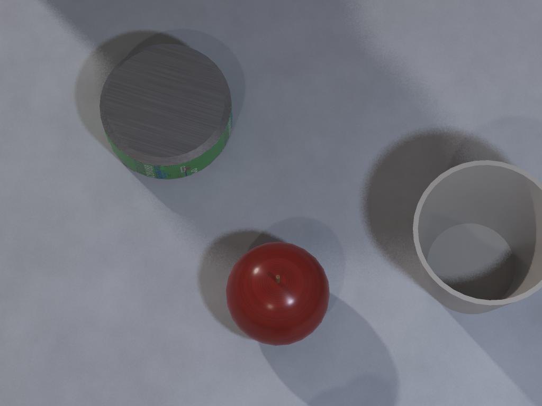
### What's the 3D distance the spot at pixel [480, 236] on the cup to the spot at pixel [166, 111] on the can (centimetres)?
21.8

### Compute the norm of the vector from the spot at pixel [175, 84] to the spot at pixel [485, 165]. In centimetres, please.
20.7

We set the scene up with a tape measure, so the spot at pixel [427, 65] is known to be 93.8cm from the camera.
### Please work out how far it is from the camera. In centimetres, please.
93.8

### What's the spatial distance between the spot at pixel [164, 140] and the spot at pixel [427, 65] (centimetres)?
19.7

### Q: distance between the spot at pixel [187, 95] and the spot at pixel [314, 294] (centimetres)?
16.4

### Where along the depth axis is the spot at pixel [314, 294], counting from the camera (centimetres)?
83.2

